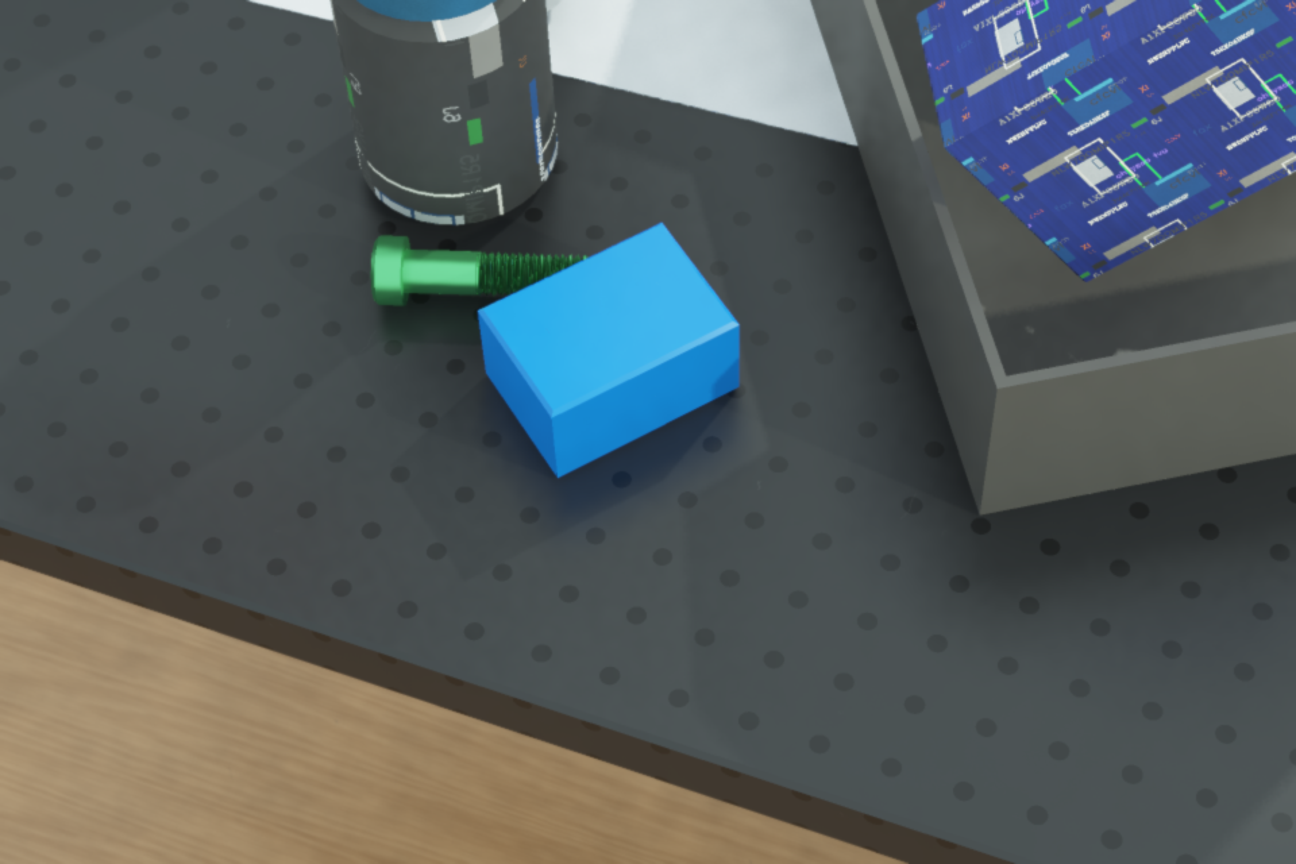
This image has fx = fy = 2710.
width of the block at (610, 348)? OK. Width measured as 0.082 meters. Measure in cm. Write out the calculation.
True size = 8.2 cm (given)
No estimate is needed, so the answer is 8.2 cm.
